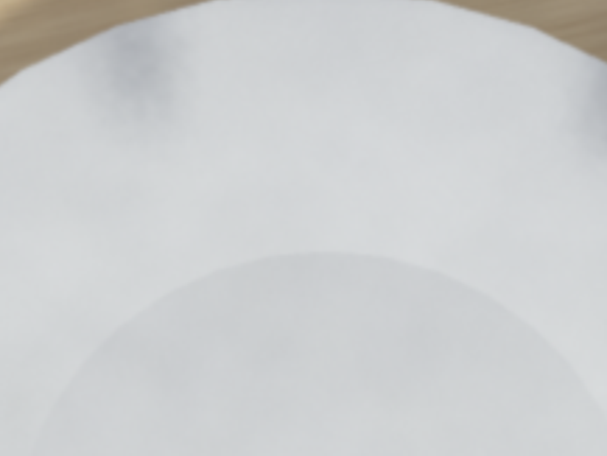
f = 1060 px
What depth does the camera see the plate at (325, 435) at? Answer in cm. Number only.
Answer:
22.8
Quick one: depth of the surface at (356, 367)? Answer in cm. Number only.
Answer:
22.8
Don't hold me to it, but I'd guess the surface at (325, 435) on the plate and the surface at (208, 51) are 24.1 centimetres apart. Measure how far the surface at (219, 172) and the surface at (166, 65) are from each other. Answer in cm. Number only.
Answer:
2.4
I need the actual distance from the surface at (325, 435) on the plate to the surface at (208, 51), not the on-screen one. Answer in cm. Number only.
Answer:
8.4
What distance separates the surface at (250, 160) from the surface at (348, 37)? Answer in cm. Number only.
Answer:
3.2
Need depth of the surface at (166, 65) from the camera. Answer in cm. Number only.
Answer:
22.1
